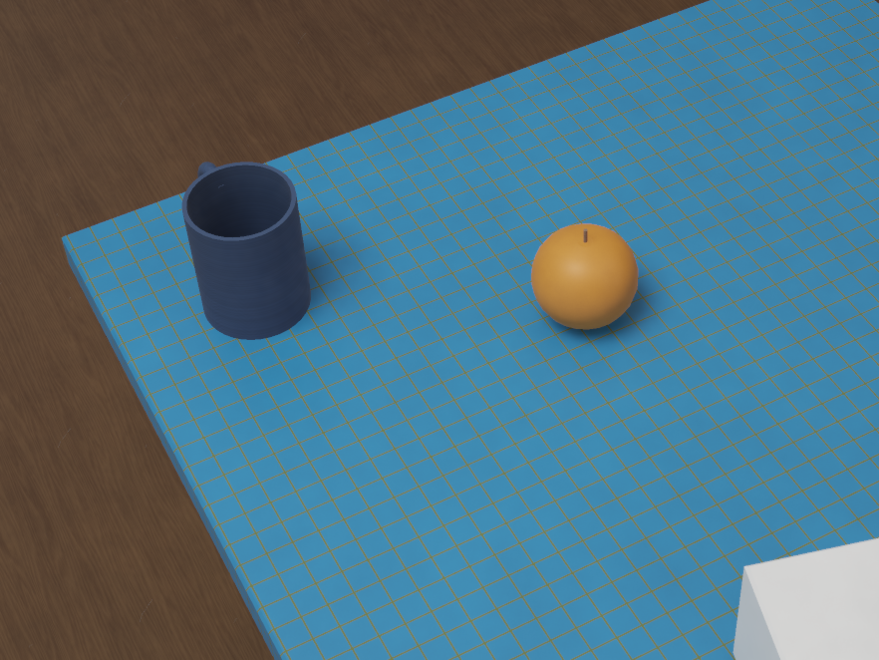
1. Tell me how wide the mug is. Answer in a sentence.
I'd put it at 2.7 inches.
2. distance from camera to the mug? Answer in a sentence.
It's roughly 43.5 inches from the lens.
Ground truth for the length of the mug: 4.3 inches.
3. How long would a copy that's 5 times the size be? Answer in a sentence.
Going by the figure you gave, it's 21.5 inches.
